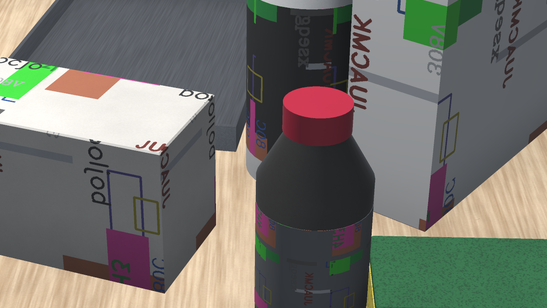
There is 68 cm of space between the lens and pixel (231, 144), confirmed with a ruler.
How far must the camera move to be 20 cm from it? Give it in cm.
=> 48
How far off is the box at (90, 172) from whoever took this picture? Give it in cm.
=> 53.6
